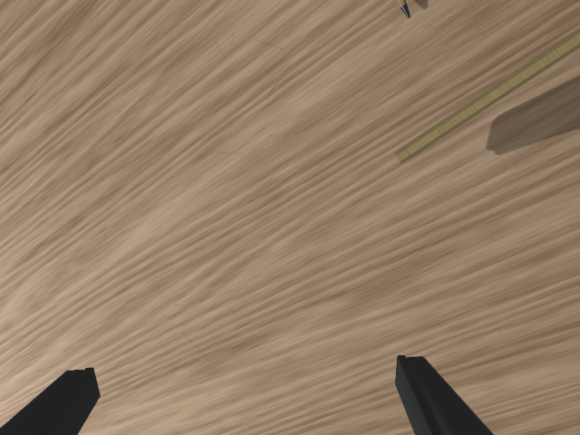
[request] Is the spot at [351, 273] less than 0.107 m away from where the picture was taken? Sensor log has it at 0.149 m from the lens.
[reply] No.
